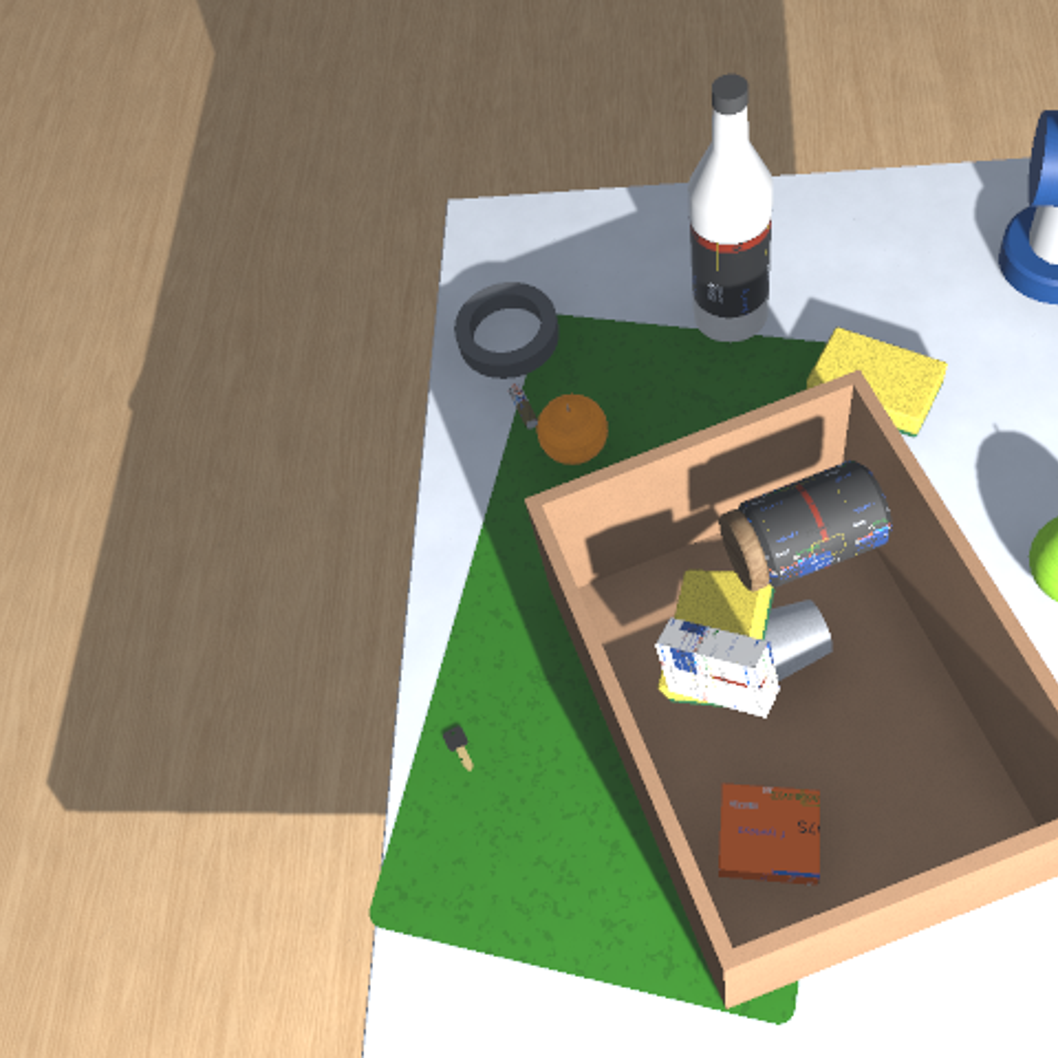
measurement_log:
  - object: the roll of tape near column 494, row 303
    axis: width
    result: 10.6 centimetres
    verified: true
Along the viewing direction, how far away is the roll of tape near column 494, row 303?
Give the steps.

Actual size ≈ 10.6 cm, as given
Opposite edges: (457, 343), (555, 318)
Size in pixels = √((555 - 457)² + (343 - 318)²) = 101 px
Focal length ≈ 1270 px
Distance from the camera = focal length · actual size / size in pixels = 1270 · 10.6 / 101 = 133.3 cm
